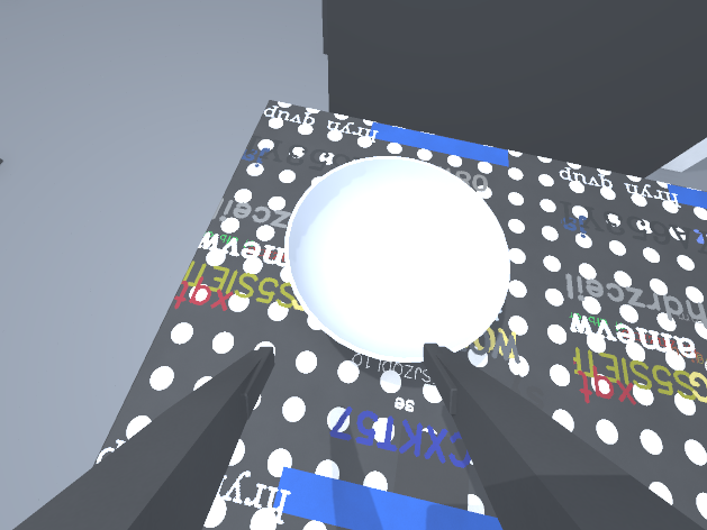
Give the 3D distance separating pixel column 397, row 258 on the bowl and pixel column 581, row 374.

18.5 centimeters.

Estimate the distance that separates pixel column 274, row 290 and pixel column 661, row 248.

39.8 centimeters.

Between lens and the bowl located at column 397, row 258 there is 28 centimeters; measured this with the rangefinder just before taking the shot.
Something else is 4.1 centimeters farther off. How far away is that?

32.1 centimeters.

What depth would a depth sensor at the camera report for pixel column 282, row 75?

153.8 centimeters.

